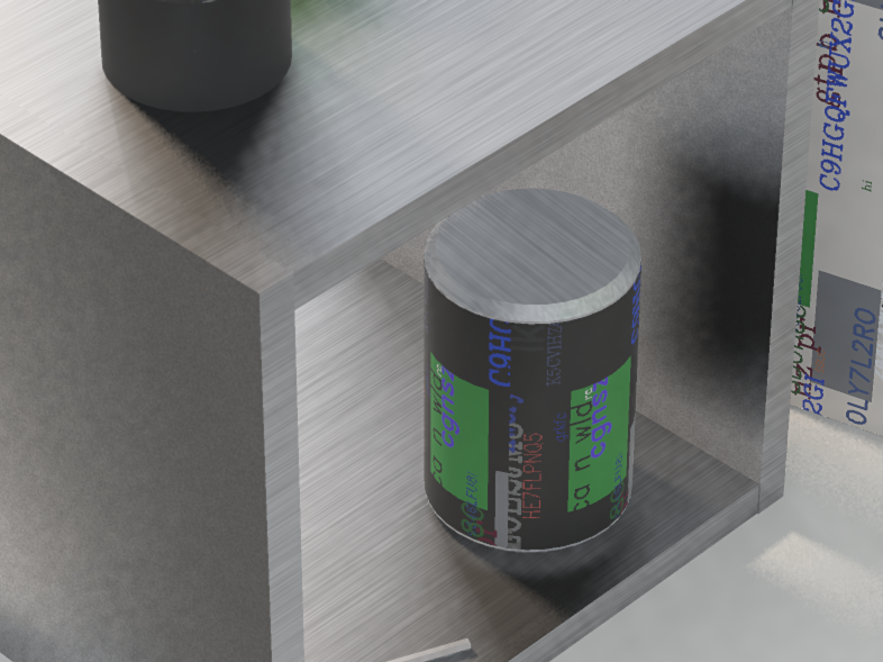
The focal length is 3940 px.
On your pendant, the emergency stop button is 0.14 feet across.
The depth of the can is 4 feet.
